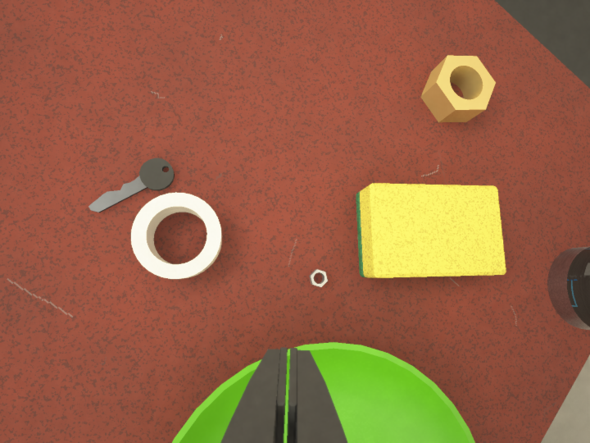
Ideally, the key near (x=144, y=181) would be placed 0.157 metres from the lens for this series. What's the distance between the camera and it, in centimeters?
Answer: Around 21.1 centimeters.
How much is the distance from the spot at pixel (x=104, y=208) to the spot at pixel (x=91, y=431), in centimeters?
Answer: 12.1 centimeters or so.
